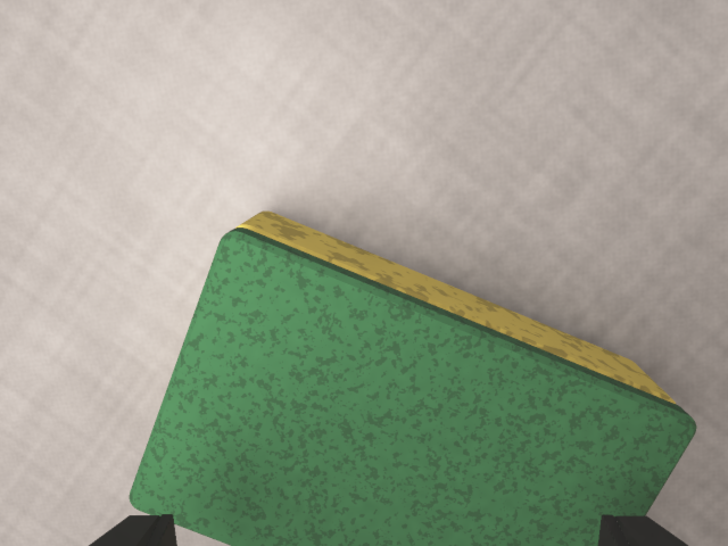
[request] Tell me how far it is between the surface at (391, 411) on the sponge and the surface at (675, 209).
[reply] About 7 cm
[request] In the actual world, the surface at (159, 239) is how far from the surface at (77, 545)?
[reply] About 8 cm
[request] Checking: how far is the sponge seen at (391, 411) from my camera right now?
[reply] About 10 cm
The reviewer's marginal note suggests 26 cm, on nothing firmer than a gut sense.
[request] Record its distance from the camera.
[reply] About 10 cm
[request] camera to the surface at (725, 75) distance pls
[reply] About 12 cm
